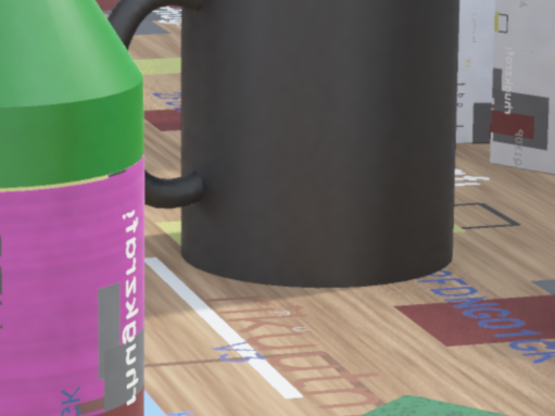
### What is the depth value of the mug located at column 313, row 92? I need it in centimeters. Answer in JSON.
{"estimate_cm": 78.6}

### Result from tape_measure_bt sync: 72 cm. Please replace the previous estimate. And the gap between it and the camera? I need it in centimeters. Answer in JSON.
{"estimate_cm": 72}

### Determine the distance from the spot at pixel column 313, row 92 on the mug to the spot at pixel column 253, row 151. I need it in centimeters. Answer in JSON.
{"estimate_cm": 2.5}

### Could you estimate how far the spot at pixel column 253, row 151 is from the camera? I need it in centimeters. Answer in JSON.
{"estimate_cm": 72.9}

